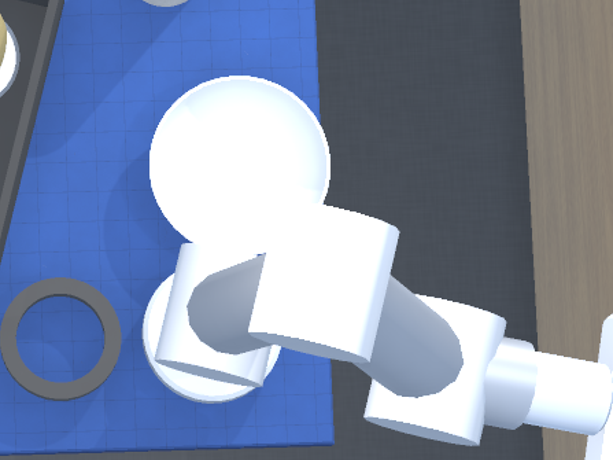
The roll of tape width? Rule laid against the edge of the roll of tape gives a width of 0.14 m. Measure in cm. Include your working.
Physical size ≈ 14.0 cm (as stated)
There's nothing to calculate: the width is 14.0 cm.
